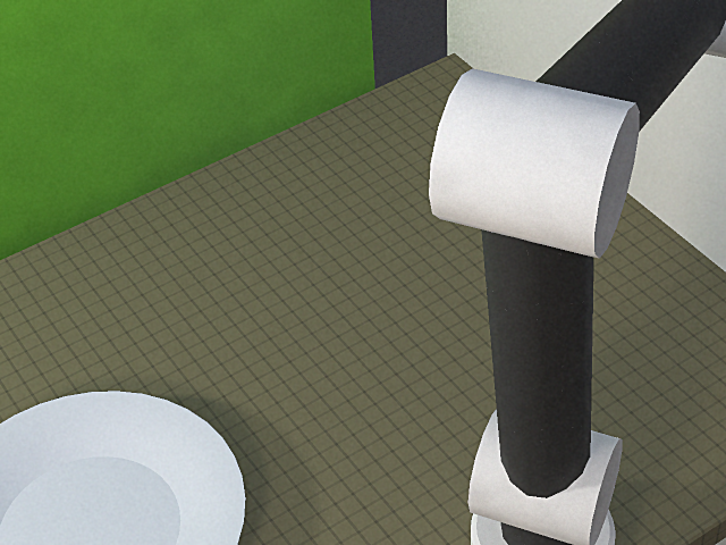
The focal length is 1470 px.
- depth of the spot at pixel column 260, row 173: 1.38 meters
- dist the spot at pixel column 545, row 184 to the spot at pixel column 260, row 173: 0.71 meters
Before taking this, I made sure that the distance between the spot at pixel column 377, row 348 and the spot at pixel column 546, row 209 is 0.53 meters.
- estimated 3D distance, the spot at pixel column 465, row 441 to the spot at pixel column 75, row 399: 0.31 meters
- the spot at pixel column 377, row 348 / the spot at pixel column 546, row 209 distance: 0.53 meters
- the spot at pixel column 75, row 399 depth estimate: 1.16 meters
